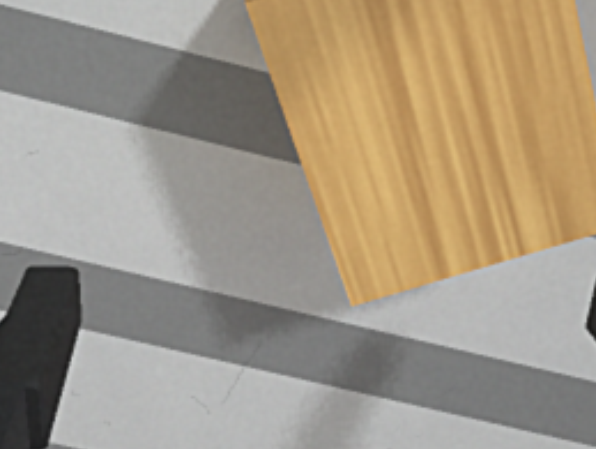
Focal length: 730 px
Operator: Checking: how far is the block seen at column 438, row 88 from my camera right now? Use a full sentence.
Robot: The camera sees the block seen at column 438, row 88 at a depth of 10 cm.
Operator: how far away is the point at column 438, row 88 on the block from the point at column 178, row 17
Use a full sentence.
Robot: The Euclidean distance from the point at column 438, row 88 on the block to the point at column 178, row 17 measures 5 cm.
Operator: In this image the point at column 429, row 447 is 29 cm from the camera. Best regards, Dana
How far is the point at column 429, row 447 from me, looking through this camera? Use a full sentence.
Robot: The distance from the camera to the point at column 429, row 447 is 29 cm.
